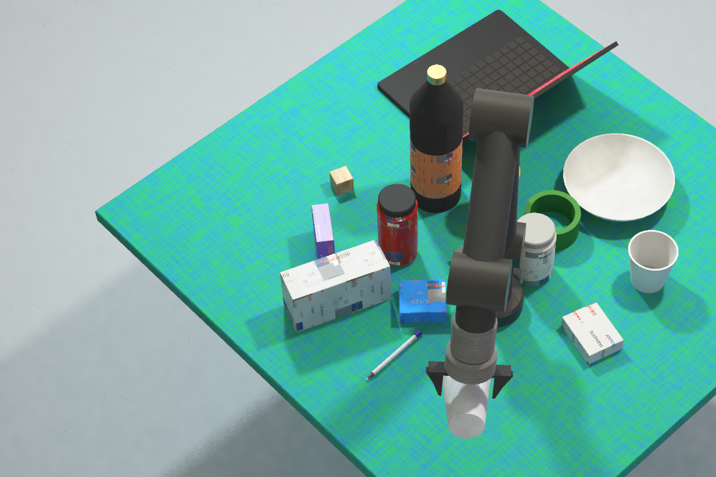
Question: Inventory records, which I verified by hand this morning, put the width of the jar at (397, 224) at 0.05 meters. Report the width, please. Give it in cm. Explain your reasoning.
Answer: Actual size: about 5.0 cm, as given
No estimate is needed, so the answer is 5.0 cm.
